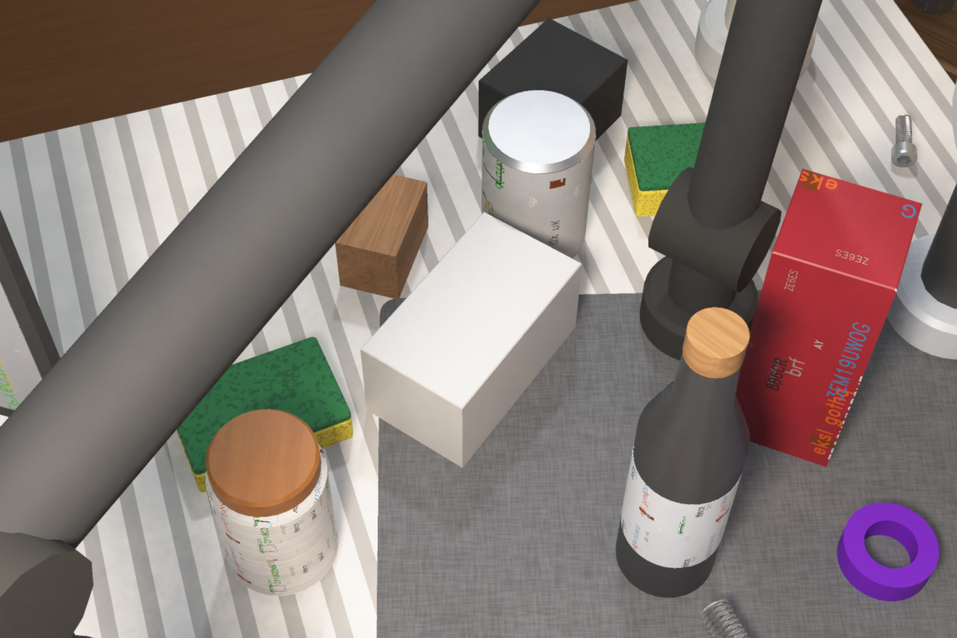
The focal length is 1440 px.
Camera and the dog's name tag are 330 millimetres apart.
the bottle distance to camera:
740 millimetres
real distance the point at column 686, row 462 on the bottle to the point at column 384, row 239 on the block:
304 millimetres
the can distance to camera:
915 millimetres
